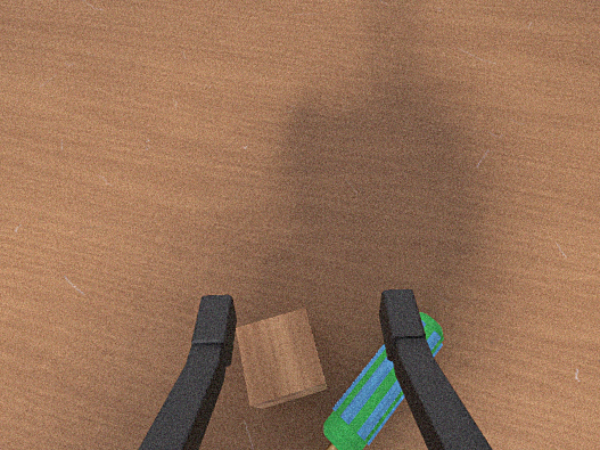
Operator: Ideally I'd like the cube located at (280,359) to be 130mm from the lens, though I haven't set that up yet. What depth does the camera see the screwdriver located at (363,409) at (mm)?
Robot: approximately 185mm
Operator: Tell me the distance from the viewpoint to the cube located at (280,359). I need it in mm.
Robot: approximately 184mm
